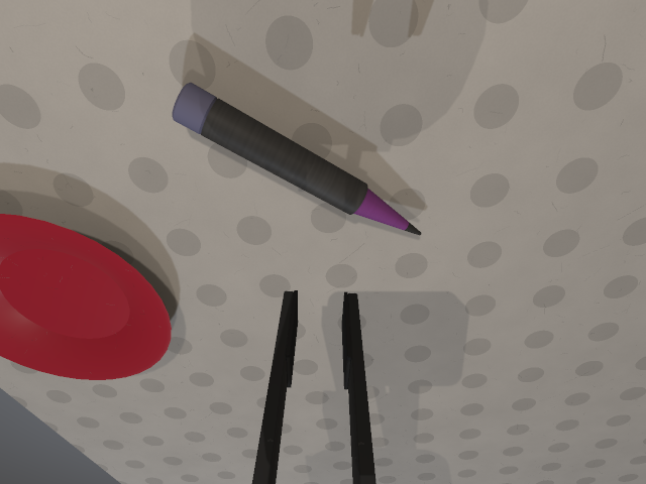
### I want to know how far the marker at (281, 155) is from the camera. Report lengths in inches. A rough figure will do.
6

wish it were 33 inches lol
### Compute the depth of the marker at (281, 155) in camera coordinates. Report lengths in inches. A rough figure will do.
6

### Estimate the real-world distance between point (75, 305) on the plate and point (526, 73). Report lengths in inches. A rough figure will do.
11

